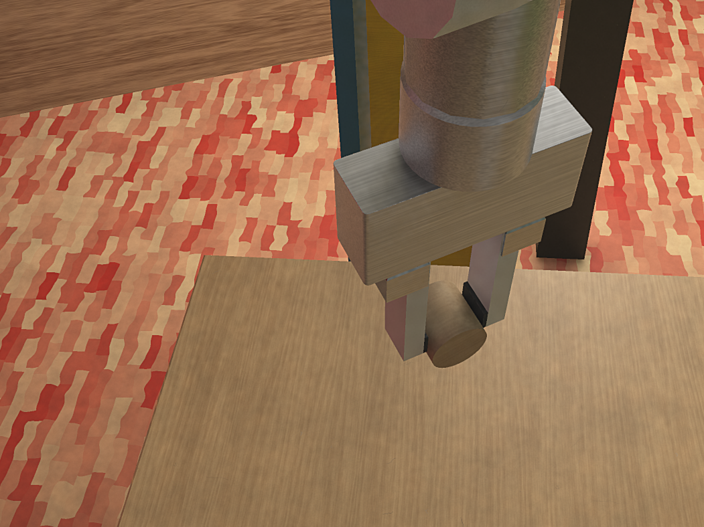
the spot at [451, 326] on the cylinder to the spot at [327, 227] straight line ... 64.3in.
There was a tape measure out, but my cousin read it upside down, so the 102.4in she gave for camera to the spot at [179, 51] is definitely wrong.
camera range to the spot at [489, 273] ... 17.4in.
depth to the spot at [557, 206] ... 15.9in.
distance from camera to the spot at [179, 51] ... 96.8in.
